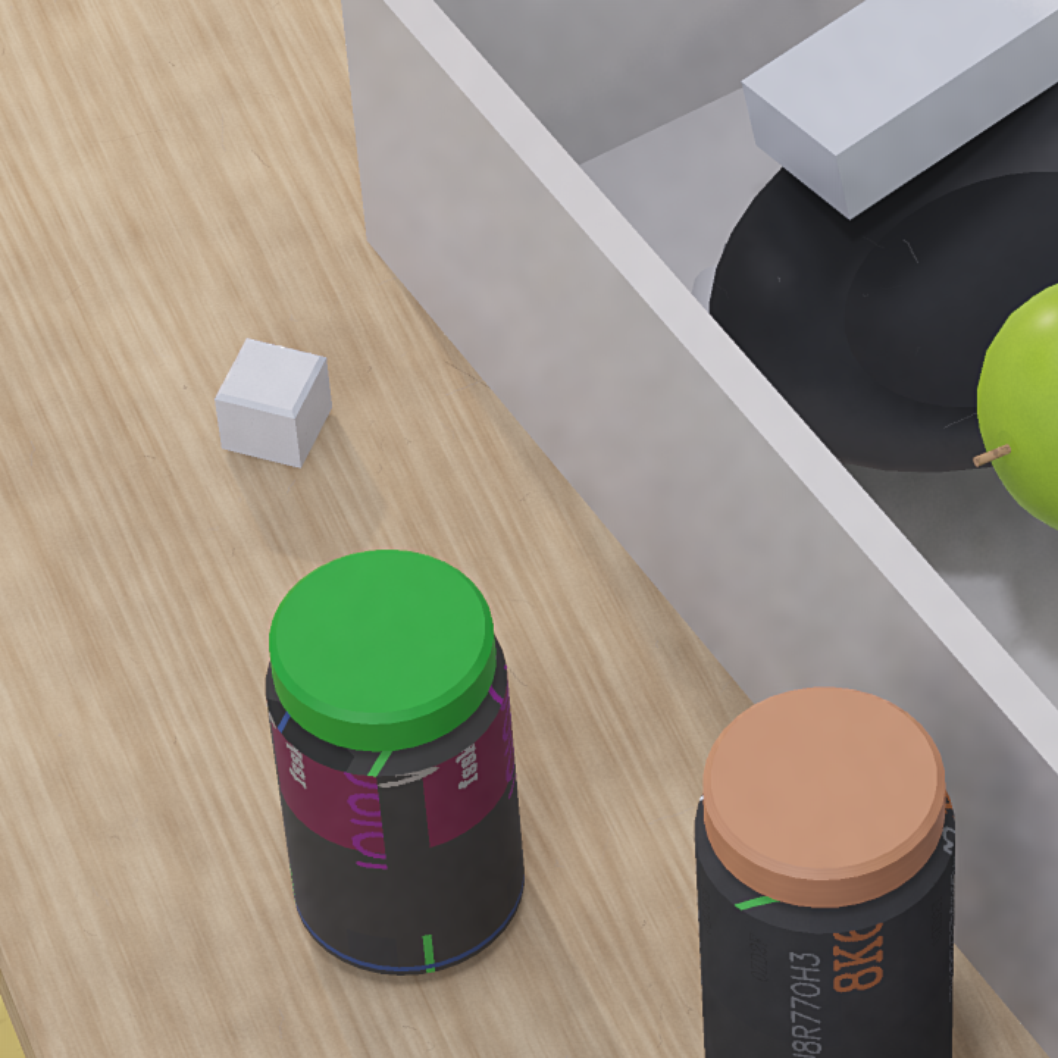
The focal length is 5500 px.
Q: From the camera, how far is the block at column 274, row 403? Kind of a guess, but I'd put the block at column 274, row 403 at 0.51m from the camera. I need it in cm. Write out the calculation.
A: Physical span ≈ 3.3 cm
Endpoints: (220, 389), (327, 416)
Span in the image = √((327 − 220)² + (416 − 389)²) = 110 px
Distance = focal length × physical span ÷ span in the image = 5500 × 3.3 ÷ 110 = 165.0 cm
